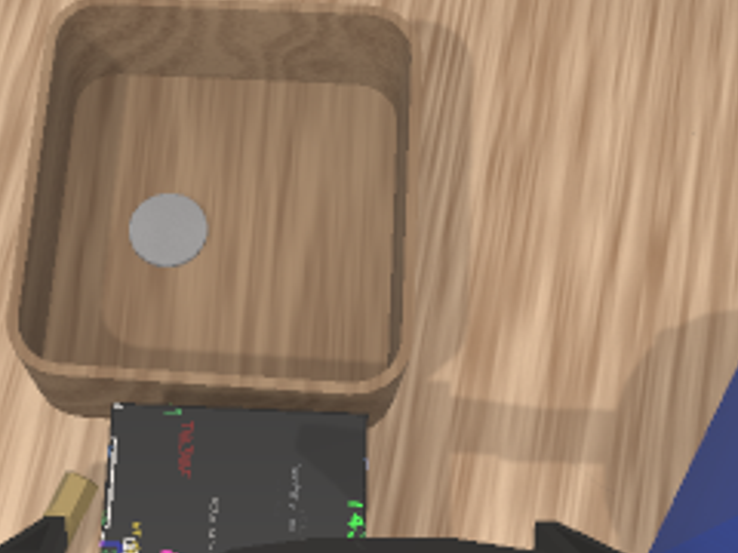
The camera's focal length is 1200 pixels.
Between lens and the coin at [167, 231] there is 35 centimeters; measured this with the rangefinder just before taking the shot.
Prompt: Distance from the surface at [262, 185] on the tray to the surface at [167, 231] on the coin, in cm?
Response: 3.2 centimetres

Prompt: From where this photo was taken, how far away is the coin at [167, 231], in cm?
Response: 35 centimetres

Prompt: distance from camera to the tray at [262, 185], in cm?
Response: 36.1 centimetres

